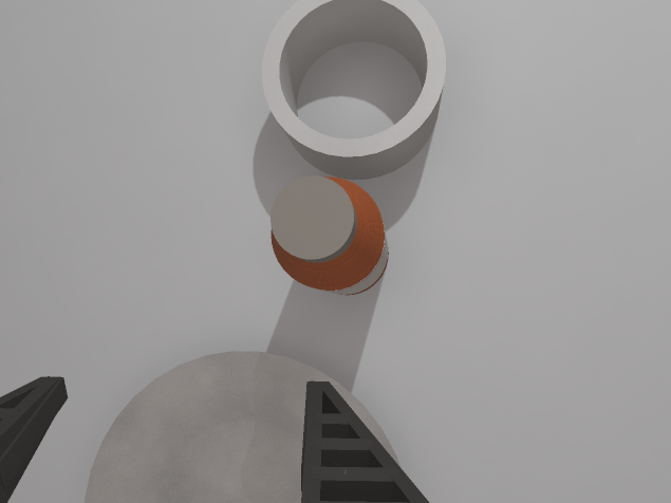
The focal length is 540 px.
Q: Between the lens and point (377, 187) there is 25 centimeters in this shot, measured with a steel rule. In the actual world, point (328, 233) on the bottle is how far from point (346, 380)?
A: 11.2 centimeters
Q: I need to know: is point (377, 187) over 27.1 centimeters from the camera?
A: No
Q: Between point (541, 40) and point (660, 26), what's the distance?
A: 5.2 centimeters
